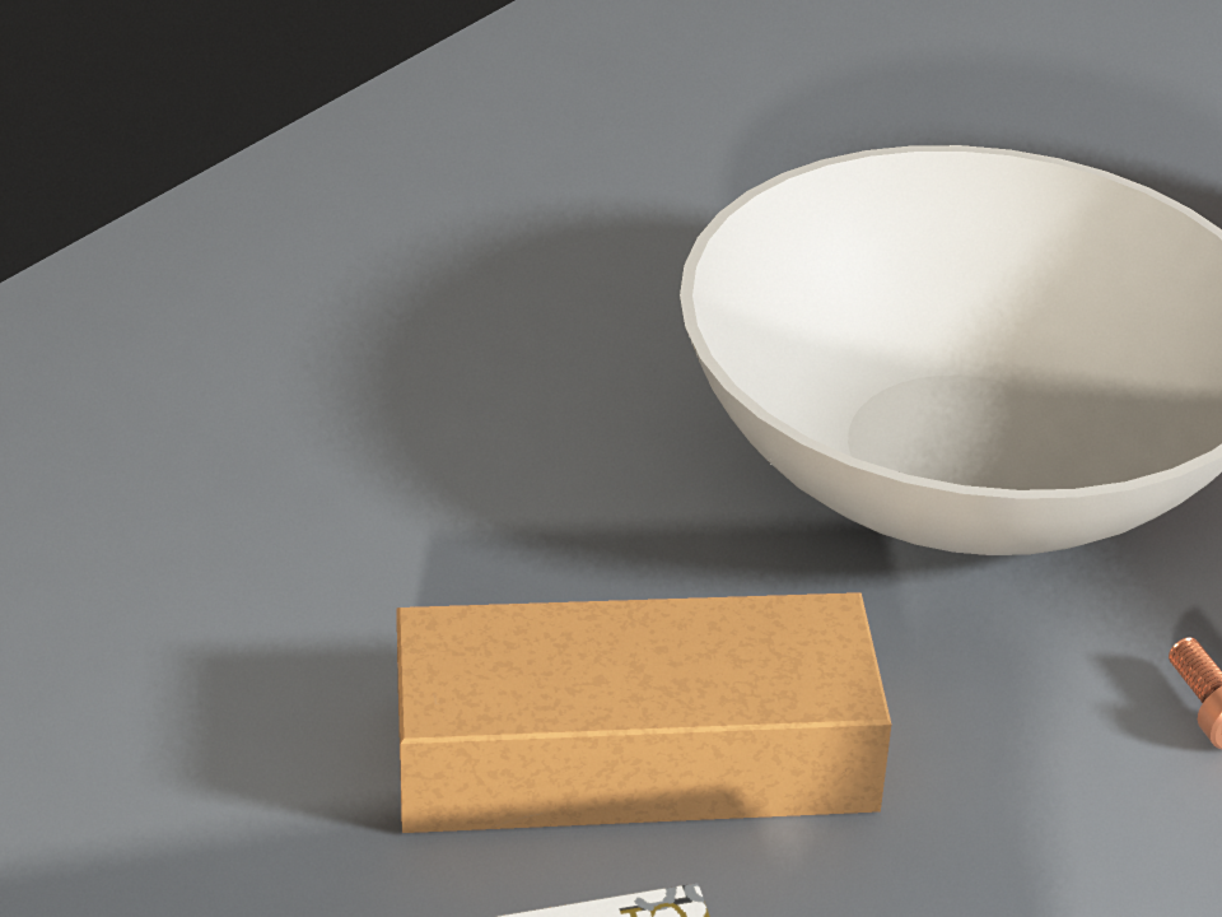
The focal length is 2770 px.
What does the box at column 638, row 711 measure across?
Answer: About 4.8 centimeters
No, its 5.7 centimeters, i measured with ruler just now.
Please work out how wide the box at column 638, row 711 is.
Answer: 5.7 centimeters
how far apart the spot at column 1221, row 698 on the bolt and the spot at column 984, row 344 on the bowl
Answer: About 17.4 centimeters
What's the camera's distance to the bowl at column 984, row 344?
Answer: About 85.4 centimeters
